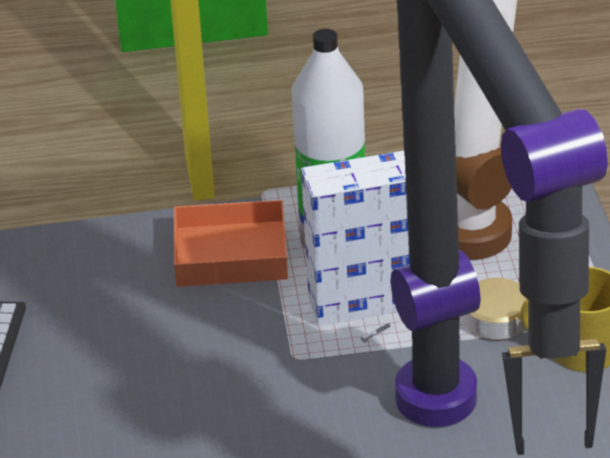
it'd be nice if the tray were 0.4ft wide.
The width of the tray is 0.5ft.
